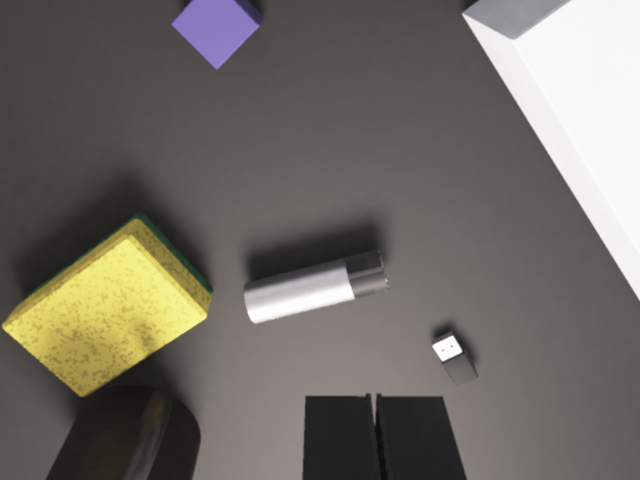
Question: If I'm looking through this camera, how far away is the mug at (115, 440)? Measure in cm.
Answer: roughly 31.5 centimetres

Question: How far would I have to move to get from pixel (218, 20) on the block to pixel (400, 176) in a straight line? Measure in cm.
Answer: roughly 11.2 centimetres

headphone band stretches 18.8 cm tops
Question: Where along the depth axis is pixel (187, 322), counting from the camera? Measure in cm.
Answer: roughly 30.4 centimetres

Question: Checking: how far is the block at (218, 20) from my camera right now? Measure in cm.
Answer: roughly 24.3 centimetres

